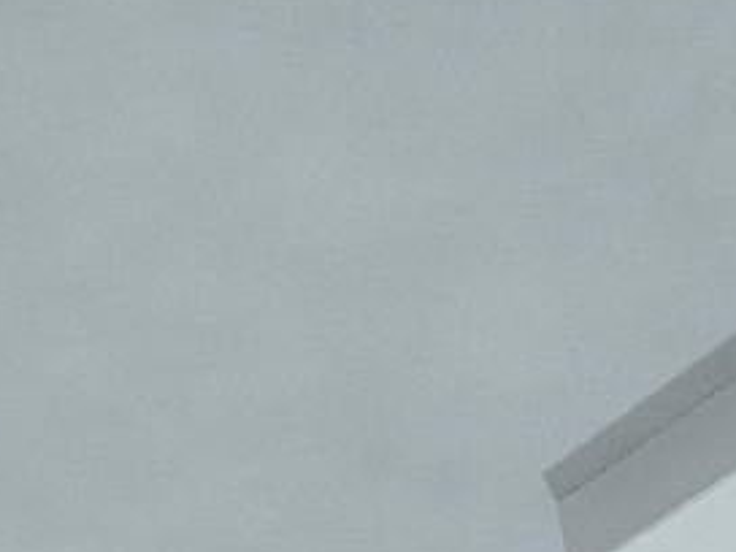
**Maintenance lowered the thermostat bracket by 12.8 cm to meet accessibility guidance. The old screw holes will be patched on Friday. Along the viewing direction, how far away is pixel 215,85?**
about 24.9 cm

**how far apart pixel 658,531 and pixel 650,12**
about 12.8 cm

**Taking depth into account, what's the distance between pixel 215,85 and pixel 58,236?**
about 4.9 cm

